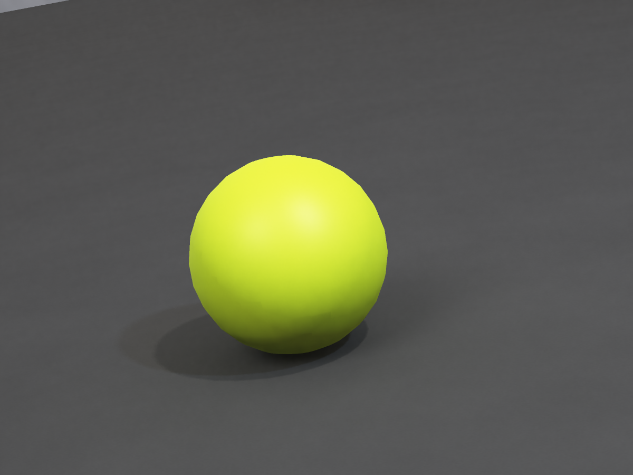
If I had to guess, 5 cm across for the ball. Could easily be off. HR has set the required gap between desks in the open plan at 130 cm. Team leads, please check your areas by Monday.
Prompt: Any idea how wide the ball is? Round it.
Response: 6 cm

